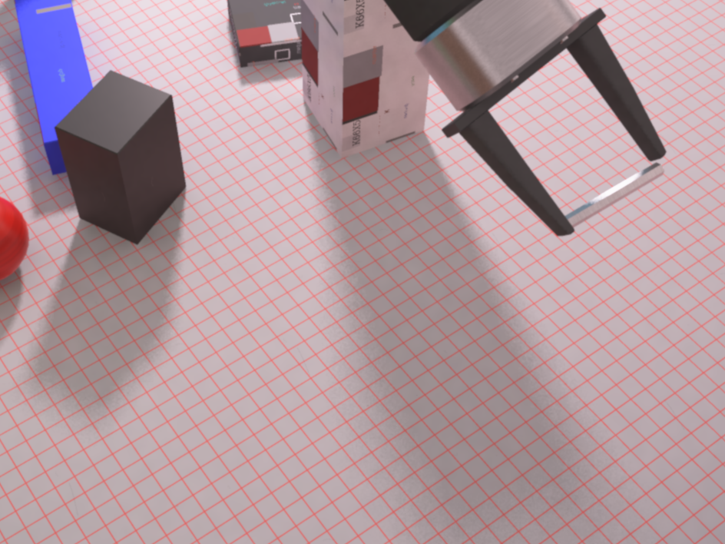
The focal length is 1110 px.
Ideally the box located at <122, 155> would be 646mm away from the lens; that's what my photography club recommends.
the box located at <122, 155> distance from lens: 747mm.
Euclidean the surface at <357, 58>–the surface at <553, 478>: 325mm.
